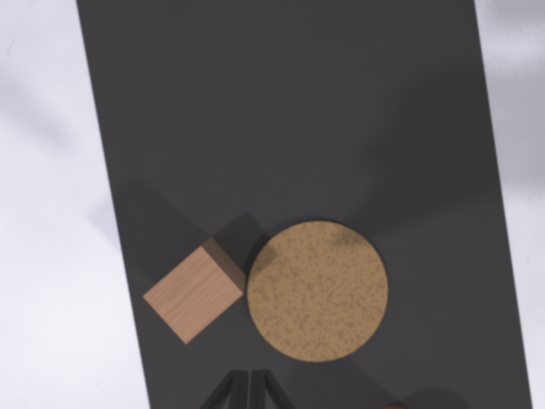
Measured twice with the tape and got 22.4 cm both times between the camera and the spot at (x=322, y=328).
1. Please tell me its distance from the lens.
22.4 cm
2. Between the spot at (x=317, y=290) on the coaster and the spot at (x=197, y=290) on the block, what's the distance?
7.6 cm
